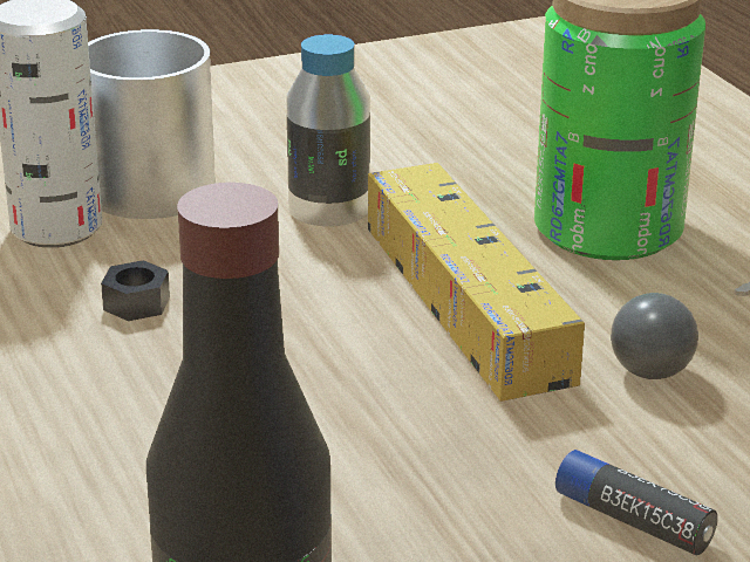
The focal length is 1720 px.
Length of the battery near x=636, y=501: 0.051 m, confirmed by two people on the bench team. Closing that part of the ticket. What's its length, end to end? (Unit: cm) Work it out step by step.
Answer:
True size = 5.1 cm, as given
No estimate is needed, so the answer is 5.1 cm.
